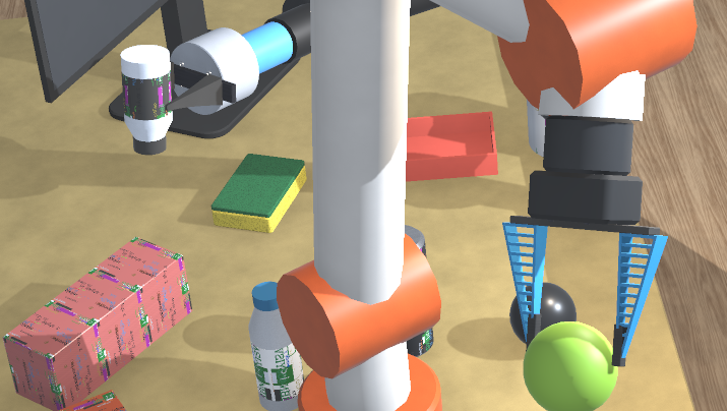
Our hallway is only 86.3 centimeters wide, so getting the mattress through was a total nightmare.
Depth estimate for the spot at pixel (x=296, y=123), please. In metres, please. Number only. 2.39
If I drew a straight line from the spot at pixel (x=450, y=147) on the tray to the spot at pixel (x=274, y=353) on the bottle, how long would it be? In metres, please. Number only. 0.49
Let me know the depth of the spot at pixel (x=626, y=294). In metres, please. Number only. 1.52
